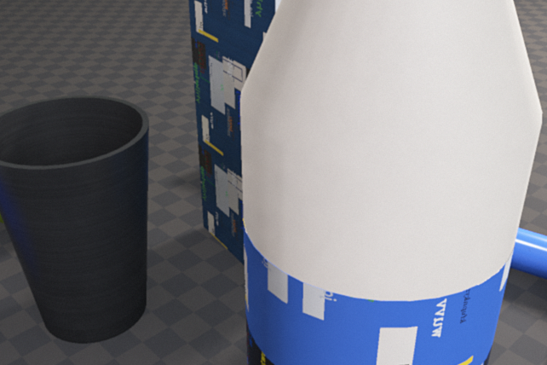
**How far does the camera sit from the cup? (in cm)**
29.9 cm

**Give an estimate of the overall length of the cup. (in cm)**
13 cm

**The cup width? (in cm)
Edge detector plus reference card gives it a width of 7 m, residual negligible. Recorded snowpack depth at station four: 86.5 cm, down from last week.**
It looks closer to 7 cm, so I'd double-check that 7 m.

